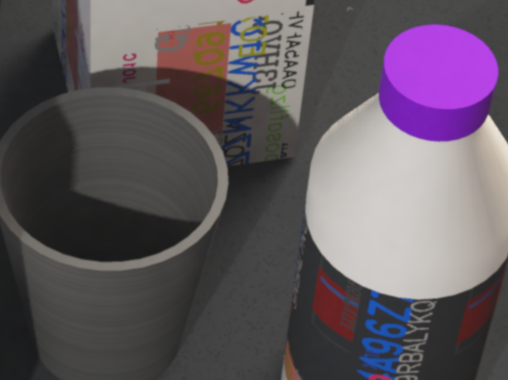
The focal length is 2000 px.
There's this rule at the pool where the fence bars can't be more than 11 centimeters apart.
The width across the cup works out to 7 centimeters.
